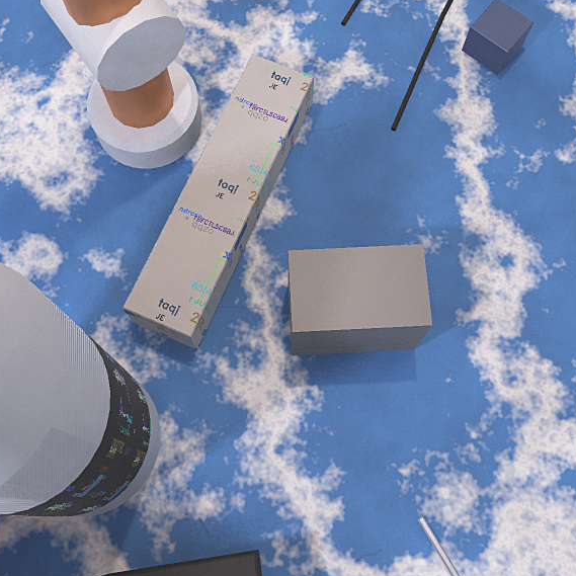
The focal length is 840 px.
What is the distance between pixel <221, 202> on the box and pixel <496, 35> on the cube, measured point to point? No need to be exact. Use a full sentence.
Measured in 3D, the distance from pixel <221, 202> on the box to pixel <496, 35> on the cube is 22 centimetres.
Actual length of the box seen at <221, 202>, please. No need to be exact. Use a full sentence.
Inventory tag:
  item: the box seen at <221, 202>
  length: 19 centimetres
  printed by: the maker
The longest visible dimension of the box seen at <221, 202> is 19 centimetres.
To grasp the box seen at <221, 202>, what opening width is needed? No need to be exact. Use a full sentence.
Measured across, the box seen at <221, 202> comes to 5 centimetres.
